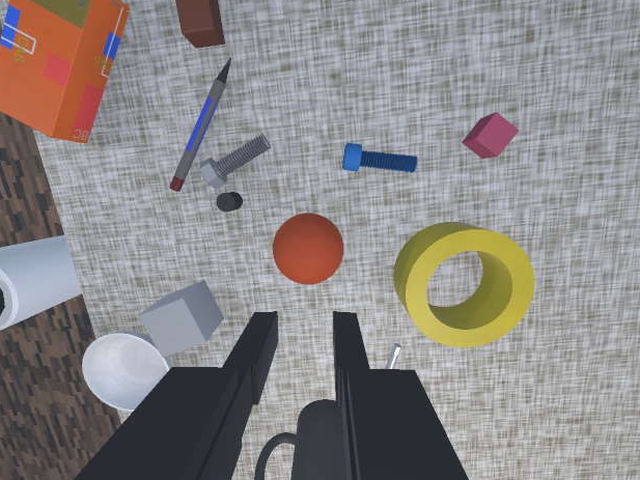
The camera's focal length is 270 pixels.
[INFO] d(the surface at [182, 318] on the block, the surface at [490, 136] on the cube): 32.6 centimetres
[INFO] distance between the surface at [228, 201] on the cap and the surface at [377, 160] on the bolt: 14.5 centimetres
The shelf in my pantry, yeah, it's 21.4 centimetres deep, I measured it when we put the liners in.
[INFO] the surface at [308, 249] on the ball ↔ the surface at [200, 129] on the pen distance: 15.9 centimetres
